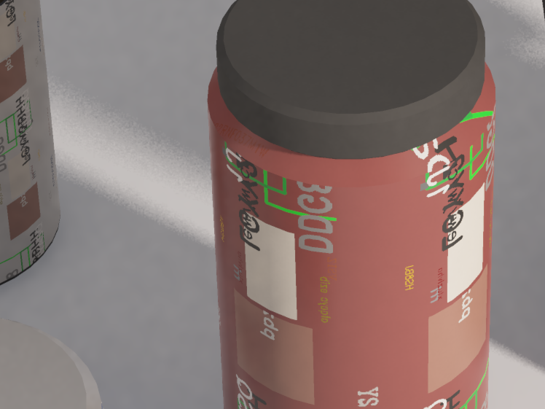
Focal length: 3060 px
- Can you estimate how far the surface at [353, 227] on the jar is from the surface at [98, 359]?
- 15.1 cm.
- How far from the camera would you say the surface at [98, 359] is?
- 91.2 cm.
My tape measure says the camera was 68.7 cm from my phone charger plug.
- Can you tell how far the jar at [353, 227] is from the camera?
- 78.6 cm.
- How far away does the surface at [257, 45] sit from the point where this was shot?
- 79 cm.
